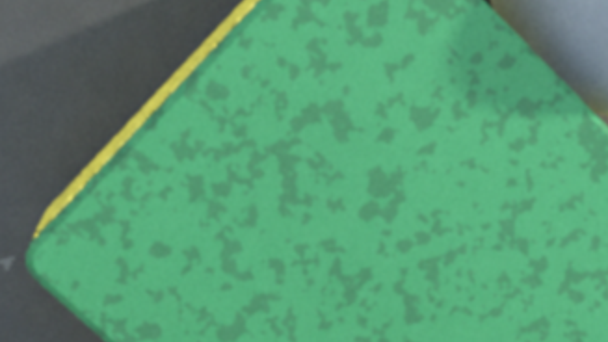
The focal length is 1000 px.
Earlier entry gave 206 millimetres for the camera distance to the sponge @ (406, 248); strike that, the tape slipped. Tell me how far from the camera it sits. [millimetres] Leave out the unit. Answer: 128
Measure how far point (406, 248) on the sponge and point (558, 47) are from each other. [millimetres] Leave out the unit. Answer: 33
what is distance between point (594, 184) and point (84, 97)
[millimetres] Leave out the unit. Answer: 73
